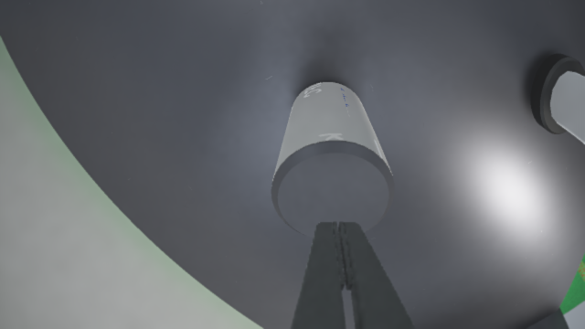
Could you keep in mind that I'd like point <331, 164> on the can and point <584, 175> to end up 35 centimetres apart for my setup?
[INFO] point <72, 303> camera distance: 23.8 centimetres.
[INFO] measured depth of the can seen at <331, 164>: 12.5 centimetres.
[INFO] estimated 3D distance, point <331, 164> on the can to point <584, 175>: 43.9 centimetres.
